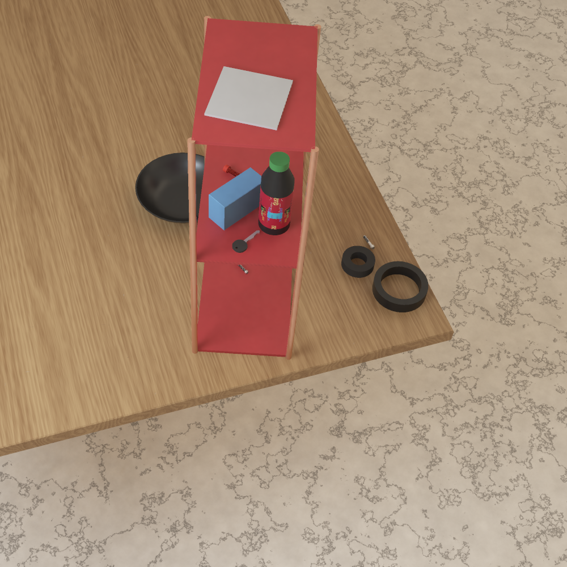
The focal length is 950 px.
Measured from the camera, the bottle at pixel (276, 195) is 144 centimetres away.
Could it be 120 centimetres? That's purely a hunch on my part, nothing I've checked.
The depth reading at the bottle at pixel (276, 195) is 144 centimetres.
